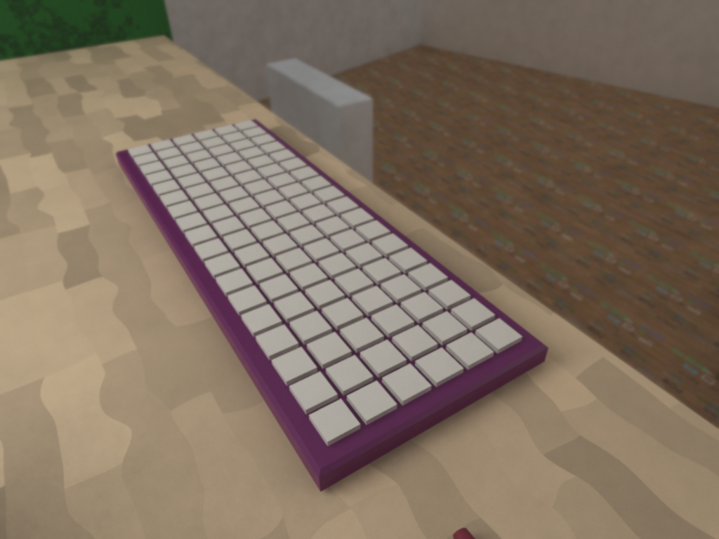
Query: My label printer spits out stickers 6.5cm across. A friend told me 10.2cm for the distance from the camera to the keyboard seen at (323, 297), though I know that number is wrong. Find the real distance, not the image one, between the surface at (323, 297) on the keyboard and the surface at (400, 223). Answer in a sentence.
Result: The Euclidean distance from the surface at (323, 297) on the keyboard to the surface at (400, 223) measures 11.2cm.
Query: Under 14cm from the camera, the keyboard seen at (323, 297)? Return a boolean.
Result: False
